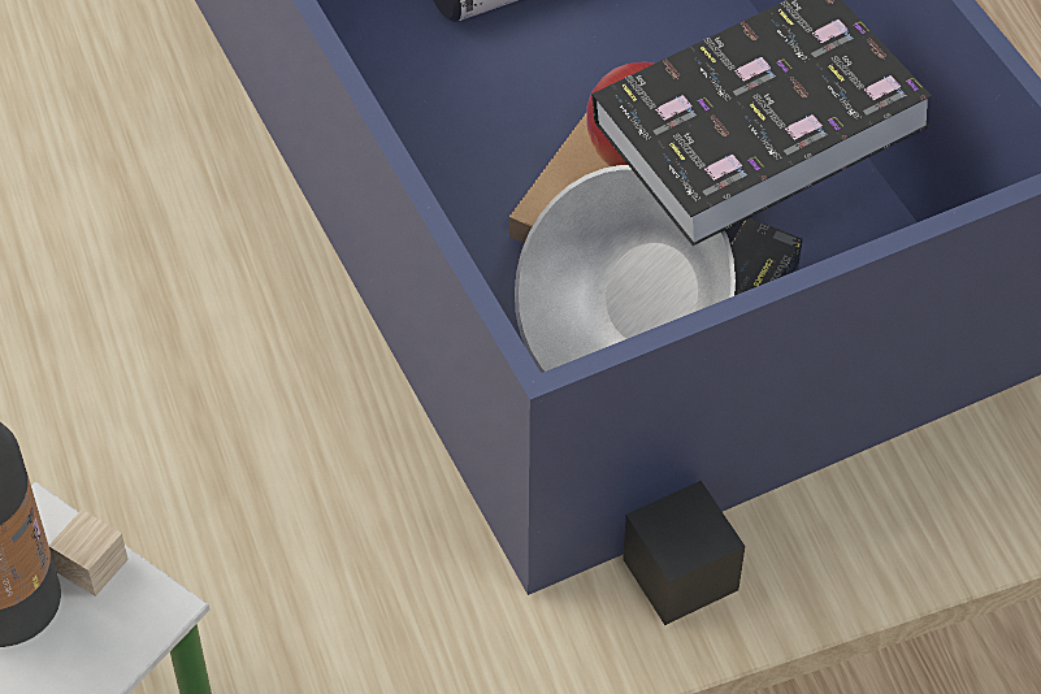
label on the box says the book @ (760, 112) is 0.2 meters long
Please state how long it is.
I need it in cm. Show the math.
True span ≈ 20.0 cm (given)
Answer: 20.0 cm
